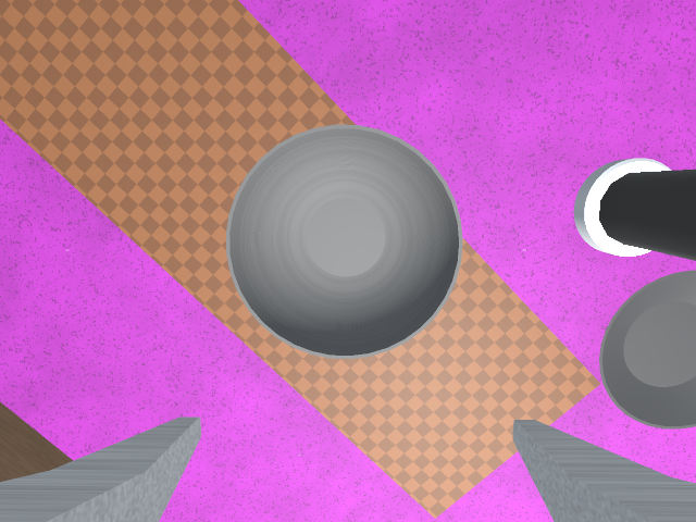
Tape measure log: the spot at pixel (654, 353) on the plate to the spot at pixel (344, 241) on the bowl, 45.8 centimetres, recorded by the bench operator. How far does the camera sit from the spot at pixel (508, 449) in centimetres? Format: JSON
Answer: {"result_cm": 58.9}
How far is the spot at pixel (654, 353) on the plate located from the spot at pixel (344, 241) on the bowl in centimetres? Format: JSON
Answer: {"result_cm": 45.8}
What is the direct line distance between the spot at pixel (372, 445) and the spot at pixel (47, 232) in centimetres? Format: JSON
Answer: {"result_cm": 54.5}
